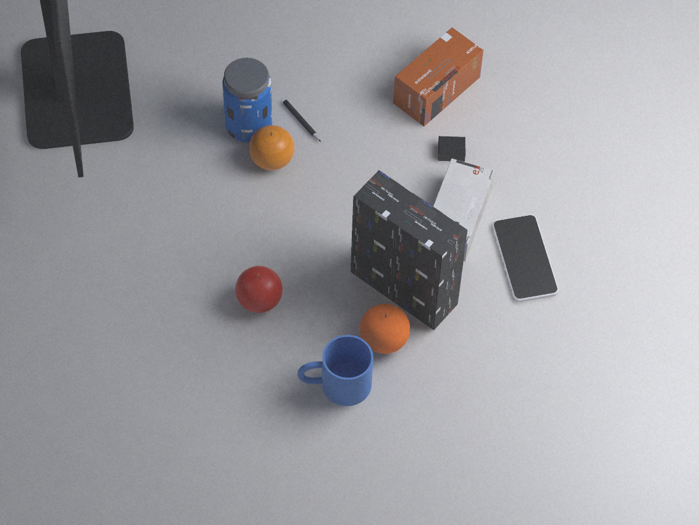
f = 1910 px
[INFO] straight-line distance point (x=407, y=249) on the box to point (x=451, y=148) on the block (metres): 0.33
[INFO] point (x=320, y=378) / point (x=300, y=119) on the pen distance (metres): 0.48
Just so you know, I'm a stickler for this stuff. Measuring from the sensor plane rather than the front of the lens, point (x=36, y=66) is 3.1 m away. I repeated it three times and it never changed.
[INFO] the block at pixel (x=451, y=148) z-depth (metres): 3.01
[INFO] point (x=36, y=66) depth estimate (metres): 3.1
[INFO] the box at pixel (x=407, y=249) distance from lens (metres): 2.74
